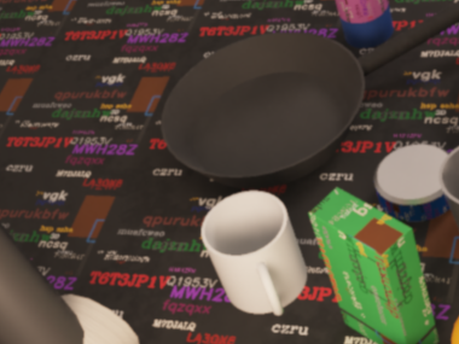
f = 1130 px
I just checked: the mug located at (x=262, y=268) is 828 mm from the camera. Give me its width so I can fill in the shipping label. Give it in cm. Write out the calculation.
Depth = 82.8 cm, as given
Edges: (217, 269), (296, 240)
Span in pixels = √((296 − 217)² + (269 − 240)²) = 84 px
Actual span = depth × span in pixels / focal length = 82.8 × 84 / 1130 = 6.2 cm
